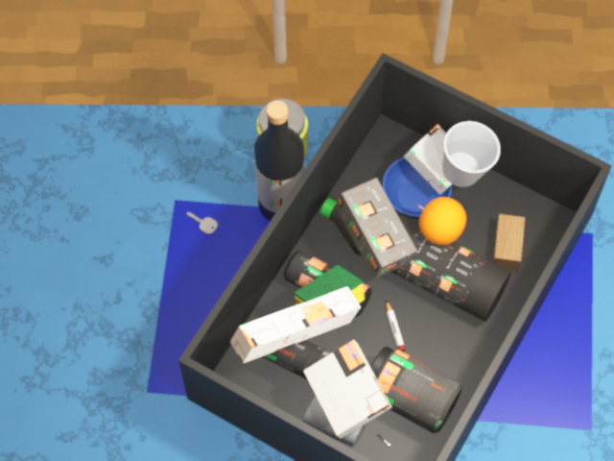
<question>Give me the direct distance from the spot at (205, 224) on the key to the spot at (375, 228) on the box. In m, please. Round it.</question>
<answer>around 0.3 meters</answer>
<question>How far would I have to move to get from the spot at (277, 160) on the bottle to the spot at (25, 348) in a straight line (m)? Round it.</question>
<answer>around 0.5 meters</answer>
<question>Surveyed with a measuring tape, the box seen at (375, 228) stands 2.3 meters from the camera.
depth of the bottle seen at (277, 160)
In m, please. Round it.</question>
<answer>around 2.3 meters</answer>
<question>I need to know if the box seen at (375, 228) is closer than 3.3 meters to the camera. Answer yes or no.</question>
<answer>yes</answer>
